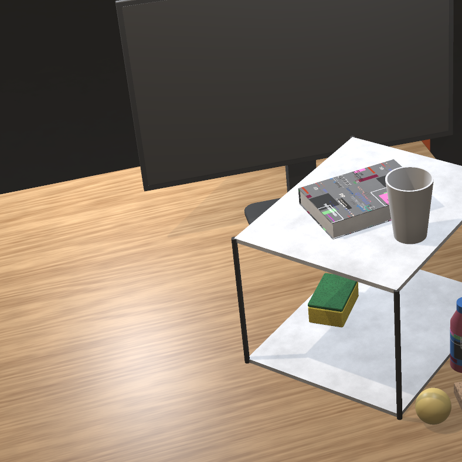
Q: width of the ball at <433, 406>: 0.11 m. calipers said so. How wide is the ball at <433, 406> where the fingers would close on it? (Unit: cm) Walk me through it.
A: Actual size ≈ 11.0 cm (your figure)
No estimate is needed, so the answer is 11.0 cm.
